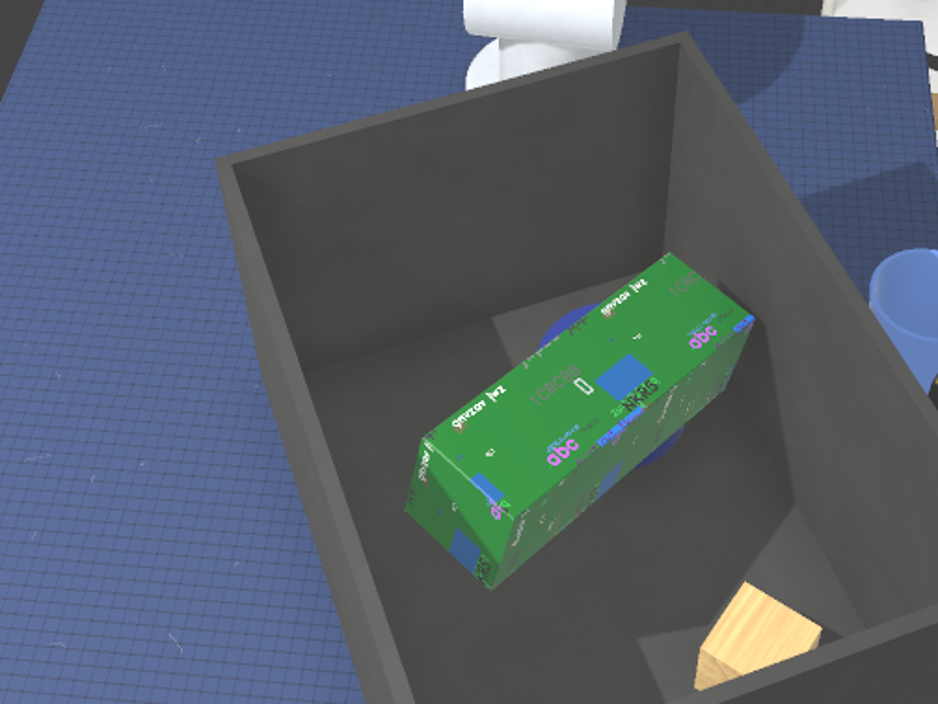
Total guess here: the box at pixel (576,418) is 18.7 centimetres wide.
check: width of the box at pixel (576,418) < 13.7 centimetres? Yes.
